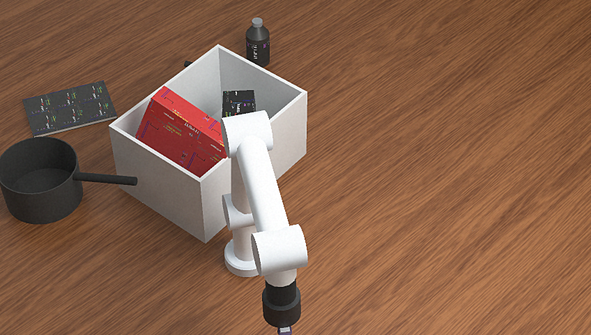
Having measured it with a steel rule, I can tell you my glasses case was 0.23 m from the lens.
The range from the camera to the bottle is 2.89 m.
